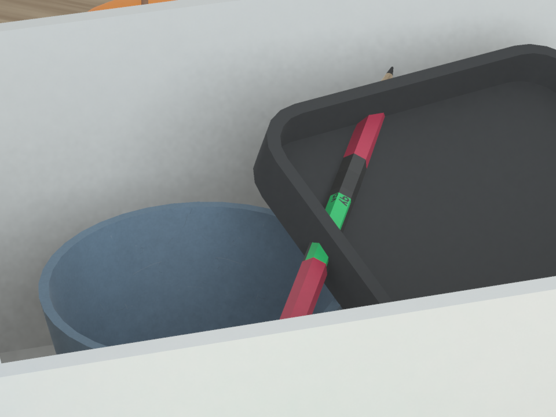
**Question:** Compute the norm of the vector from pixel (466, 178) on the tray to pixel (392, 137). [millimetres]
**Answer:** About 26 millimeters, straight-line.

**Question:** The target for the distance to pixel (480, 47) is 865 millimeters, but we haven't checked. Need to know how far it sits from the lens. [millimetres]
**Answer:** Looks like 798 millimeters.

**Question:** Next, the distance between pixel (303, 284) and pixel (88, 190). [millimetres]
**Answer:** Roughly 138 millimeters.

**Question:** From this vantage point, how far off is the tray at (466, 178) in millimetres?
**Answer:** 729 millimeters from the camera.

